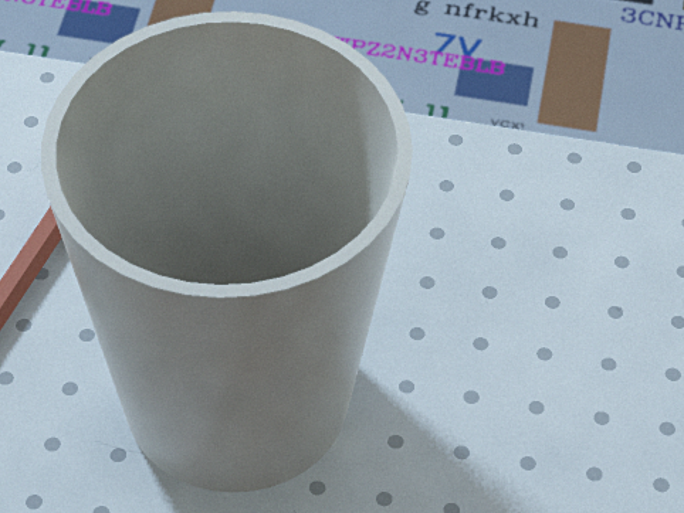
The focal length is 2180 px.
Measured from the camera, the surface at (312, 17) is 185.8 centimeters away.
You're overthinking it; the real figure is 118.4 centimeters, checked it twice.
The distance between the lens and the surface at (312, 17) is 118.4 centimeters.
